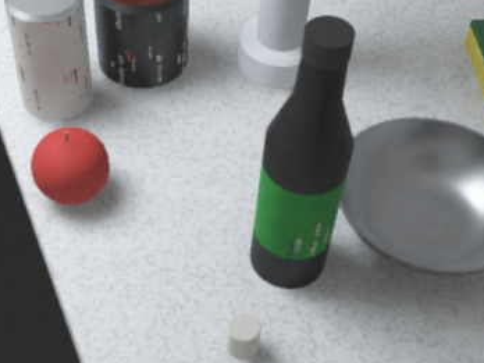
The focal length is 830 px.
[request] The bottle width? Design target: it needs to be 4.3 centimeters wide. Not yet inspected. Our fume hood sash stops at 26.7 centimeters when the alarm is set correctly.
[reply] 5.7 centimeters
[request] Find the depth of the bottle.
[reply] 53.6 centimeters
